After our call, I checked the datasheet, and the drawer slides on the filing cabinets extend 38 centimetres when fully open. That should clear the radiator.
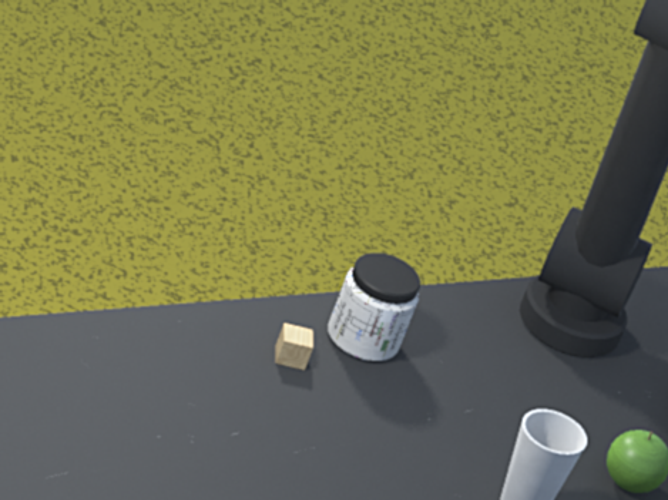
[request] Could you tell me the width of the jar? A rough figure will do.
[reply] Around 8 centimetres
